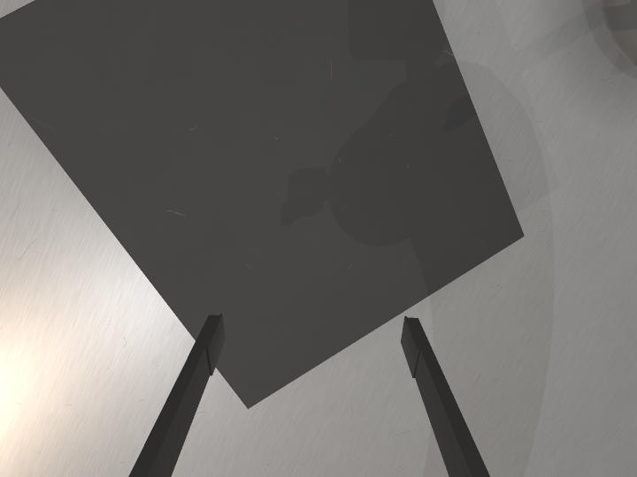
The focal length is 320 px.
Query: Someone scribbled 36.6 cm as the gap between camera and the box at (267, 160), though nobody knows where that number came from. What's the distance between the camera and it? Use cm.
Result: 17.7 cm.
